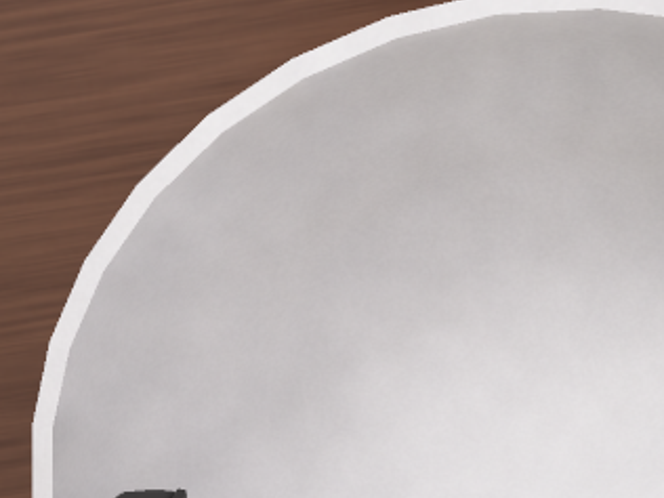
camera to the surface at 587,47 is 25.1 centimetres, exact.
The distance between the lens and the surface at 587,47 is 25.1 centimetres.
